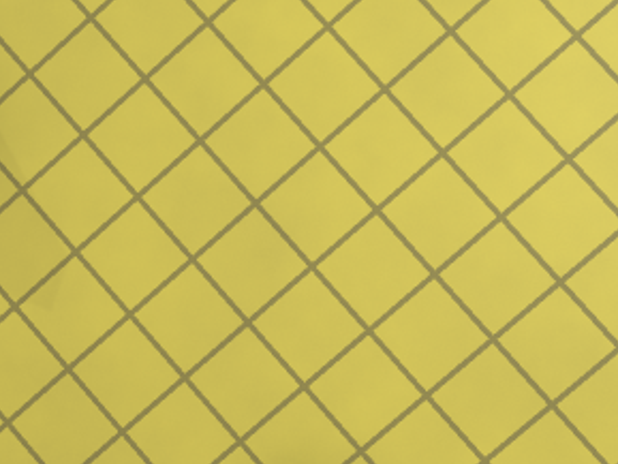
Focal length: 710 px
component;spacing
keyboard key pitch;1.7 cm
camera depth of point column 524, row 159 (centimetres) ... 30.9
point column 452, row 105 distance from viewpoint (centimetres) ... 30.8
